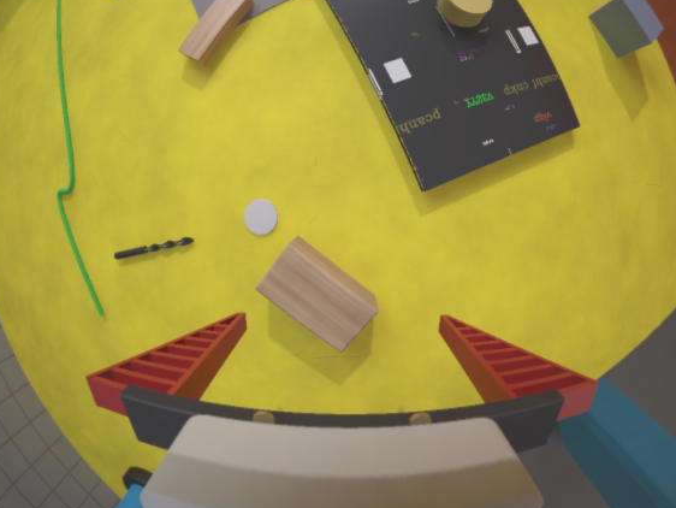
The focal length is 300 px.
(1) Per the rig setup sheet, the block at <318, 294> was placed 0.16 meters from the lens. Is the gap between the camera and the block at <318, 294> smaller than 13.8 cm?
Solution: no
